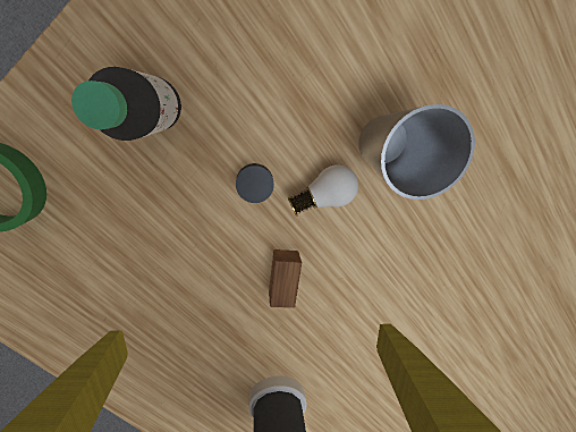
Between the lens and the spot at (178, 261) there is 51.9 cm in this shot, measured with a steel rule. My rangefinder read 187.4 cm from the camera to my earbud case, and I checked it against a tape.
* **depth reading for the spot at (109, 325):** 55.1 cm
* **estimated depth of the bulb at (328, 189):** 44.2 cm
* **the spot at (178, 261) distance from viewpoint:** 51.9 cm
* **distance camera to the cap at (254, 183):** 46.4 cm
